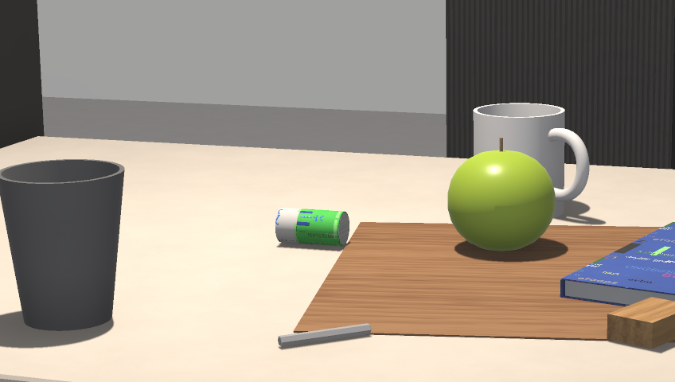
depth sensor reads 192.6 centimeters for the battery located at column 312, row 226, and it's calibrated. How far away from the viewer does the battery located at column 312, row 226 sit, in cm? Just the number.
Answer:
192.6
